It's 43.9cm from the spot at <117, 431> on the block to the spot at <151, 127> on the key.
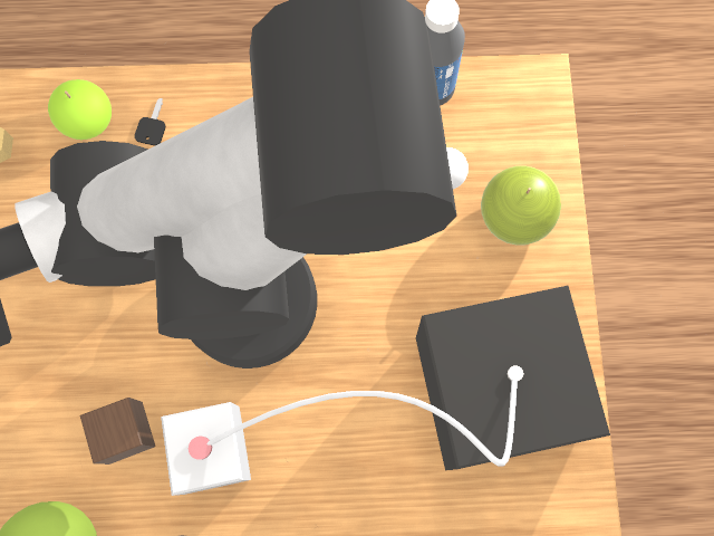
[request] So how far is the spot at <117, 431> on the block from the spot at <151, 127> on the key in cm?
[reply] 43.9cm
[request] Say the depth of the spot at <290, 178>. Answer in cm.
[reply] about 50.8cm
